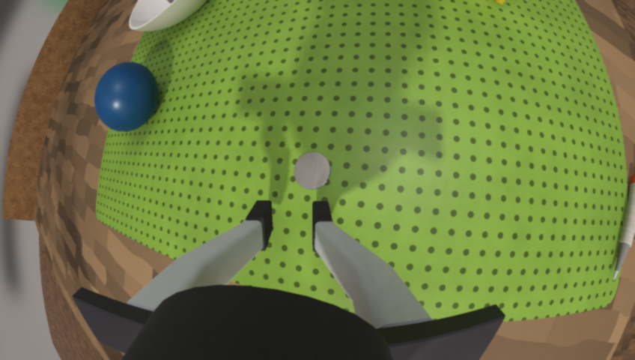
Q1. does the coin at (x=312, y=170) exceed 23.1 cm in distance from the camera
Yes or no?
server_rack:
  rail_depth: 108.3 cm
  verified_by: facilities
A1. no

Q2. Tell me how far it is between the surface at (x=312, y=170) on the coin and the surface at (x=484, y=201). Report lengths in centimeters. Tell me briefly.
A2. My estimate is 10.6 cm.

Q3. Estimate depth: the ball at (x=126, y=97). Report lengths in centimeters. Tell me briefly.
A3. 15.5 cm or so.

